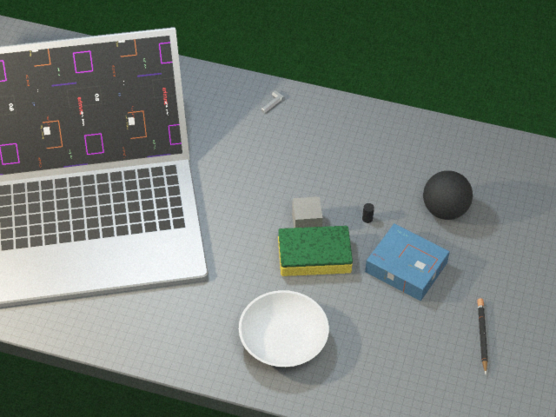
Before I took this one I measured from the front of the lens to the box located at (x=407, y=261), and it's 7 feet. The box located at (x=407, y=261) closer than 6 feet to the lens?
No
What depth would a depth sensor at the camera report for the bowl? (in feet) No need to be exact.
Depth: 7 feet.
